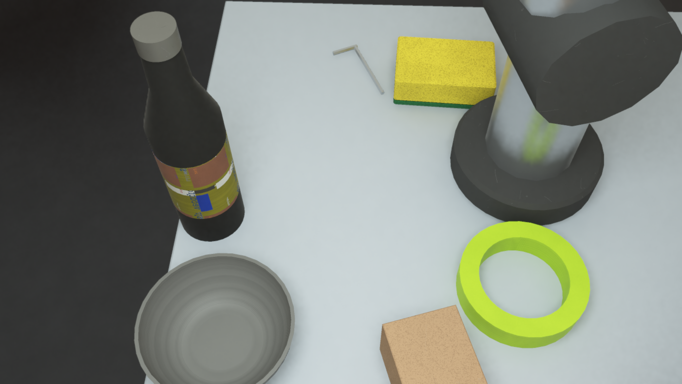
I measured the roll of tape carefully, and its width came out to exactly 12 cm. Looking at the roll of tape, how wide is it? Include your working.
Actual size = 12.0 cm, as given
No estimate is needed, so the answer is 12.0 cm.
